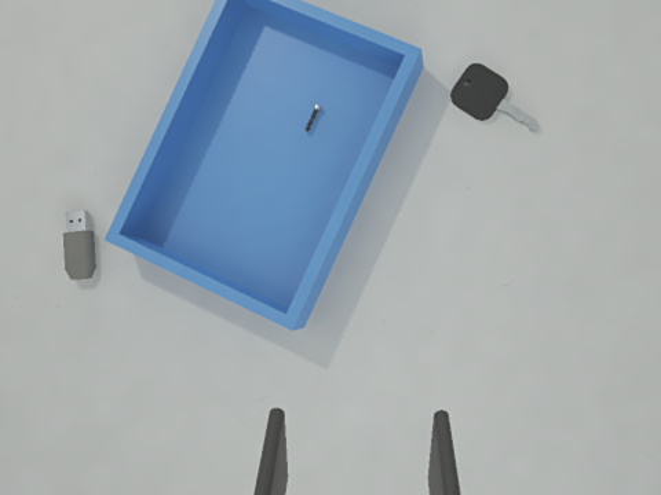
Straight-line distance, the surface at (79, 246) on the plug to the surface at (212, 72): 12 cm.
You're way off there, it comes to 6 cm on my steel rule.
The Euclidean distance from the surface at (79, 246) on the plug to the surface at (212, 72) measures 6 cm.
